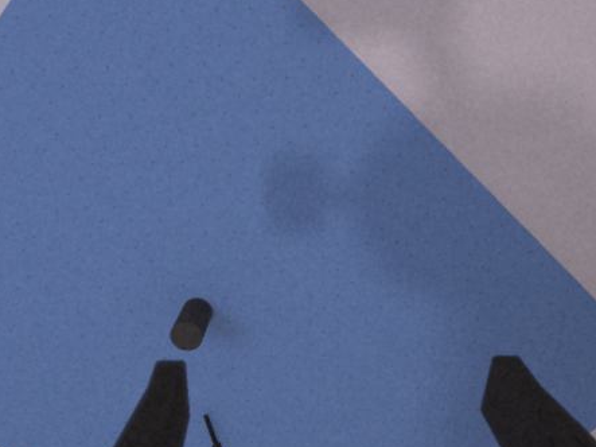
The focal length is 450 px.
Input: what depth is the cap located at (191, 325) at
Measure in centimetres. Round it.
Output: 23 cm
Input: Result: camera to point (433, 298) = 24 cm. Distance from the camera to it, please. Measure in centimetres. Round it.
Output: 24 cm
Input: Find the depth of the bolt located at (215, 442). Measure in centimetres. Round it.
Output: 27 cm
